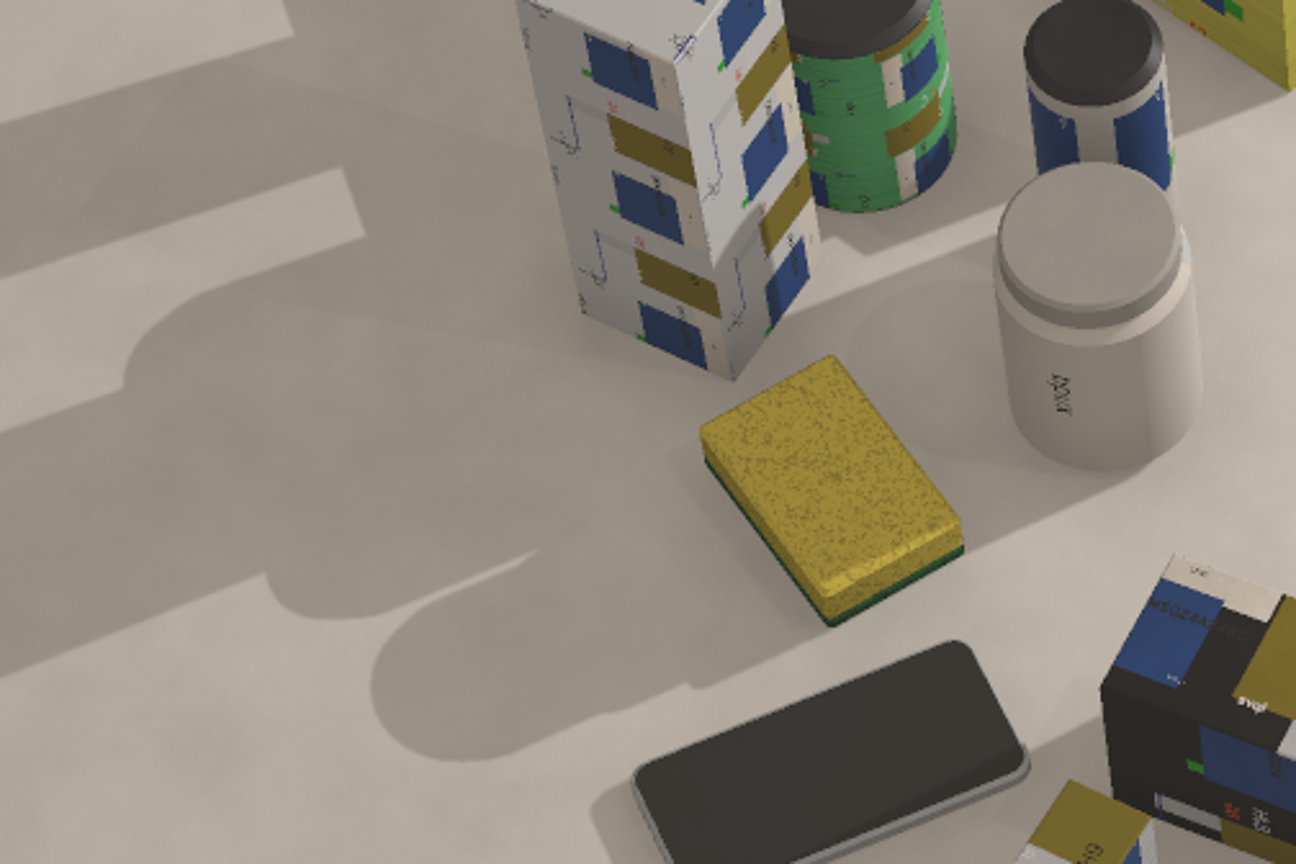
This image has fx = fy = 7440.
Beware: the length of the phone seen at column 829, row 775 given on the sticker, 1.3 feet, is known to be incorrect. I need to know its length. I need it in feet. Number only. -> 0.5
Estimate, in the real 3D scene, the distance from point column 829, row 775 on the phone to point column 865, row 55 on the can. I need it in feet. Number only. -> 0.9
